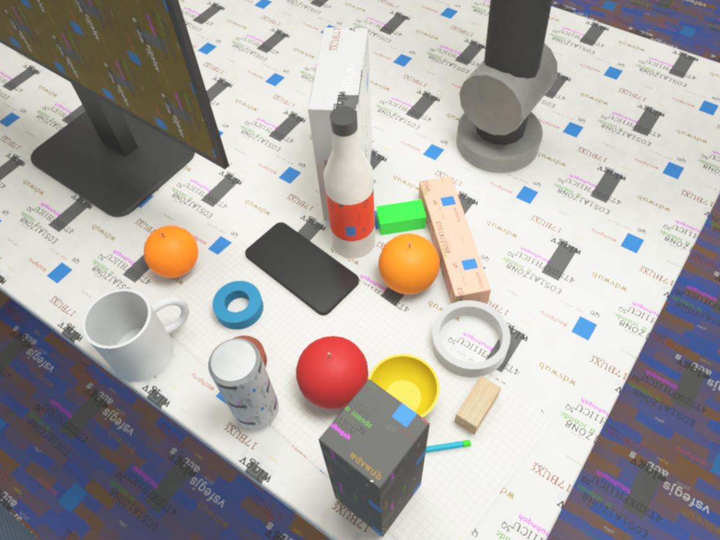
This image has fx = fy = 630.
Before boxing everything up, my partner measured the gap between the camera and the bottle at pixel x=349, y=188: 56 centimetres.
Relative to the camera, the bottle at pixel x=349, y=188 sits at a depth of 56 centimetres.
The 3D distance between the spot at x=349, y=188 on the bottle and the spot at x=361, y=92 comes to 9 centimetres.
